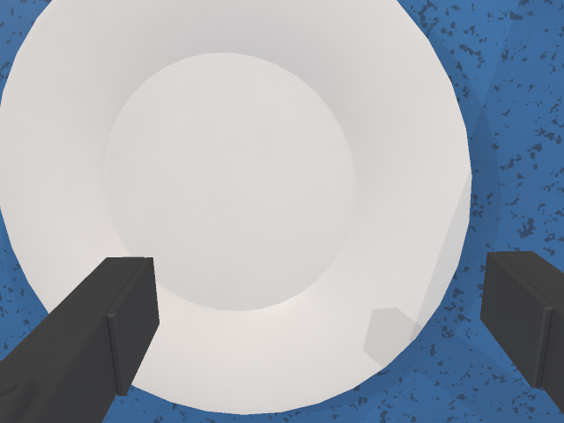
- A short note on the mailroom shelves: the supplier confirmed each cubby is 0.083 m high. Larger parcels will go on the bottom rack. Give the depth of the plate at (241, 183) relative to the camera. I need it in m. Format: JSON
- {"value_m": 0.192}
